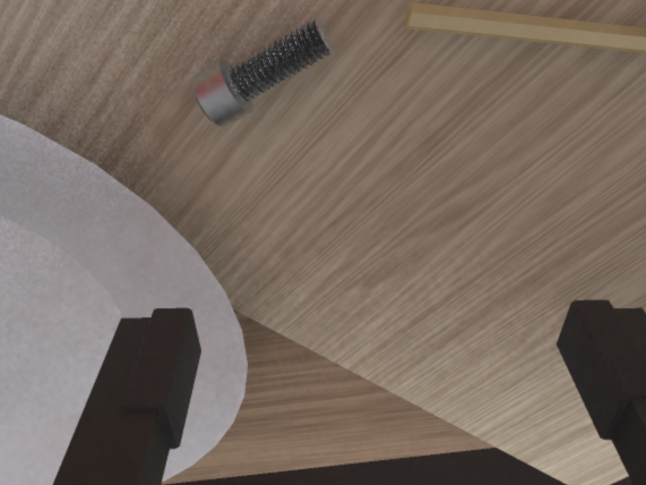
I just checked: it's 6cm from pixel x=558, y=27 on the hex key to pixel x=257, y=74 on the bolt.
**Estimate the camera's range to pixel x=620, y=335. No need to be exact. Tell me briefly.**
8cm.

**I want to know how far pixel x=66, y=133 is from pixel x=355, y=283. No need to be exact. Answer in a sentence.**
It comes to 8cm.

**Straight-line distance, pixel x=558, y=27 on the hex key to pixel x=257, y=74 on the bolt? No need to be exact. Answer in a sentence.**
You said it's 6cm.

